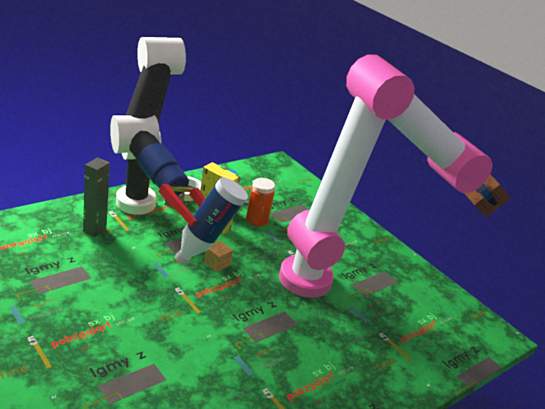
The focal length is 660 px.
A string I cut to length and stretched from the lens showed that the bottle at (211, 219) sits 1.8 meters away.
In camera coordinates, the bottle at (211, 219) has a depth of 1.8 meters.
